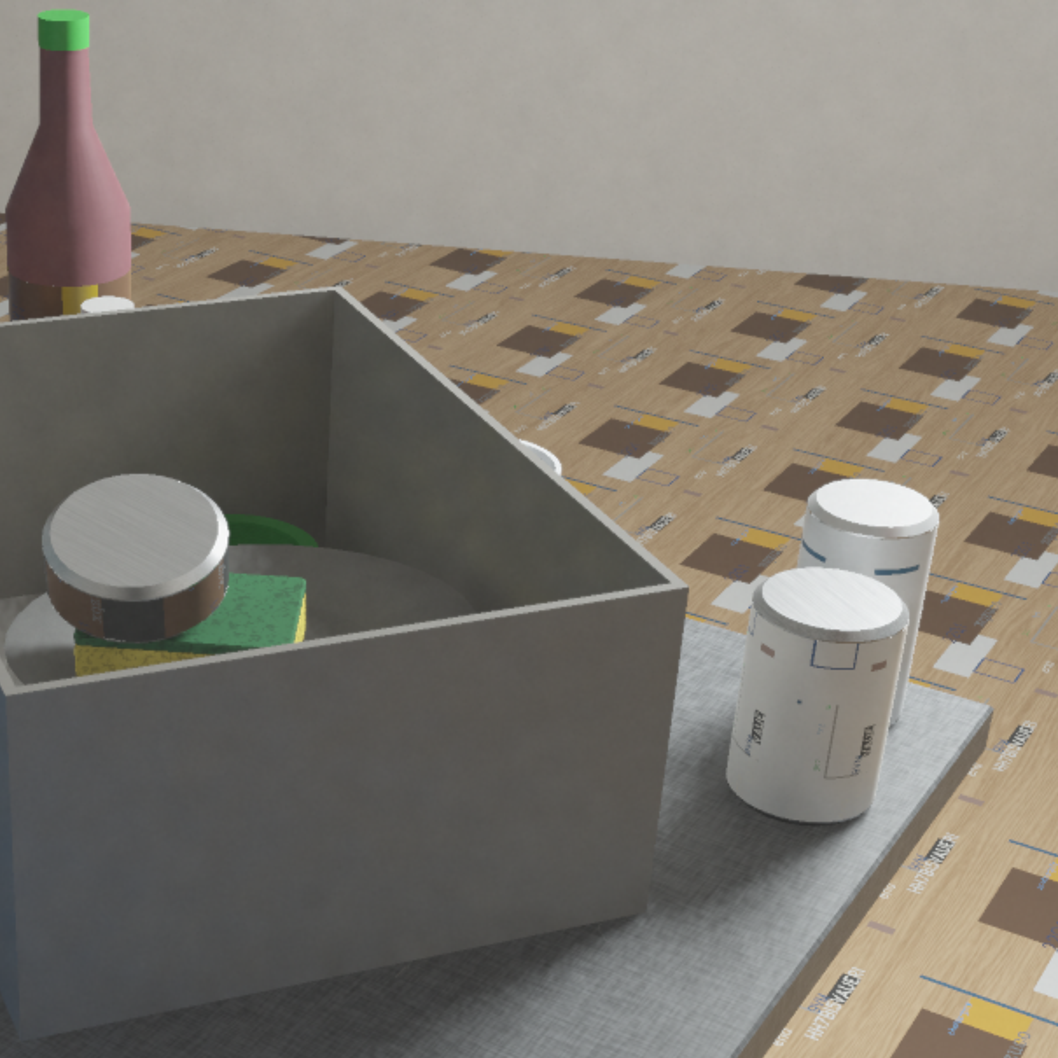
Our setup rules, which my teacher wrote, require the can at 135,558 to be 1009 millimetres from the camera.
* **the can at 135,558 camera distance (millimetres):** 980
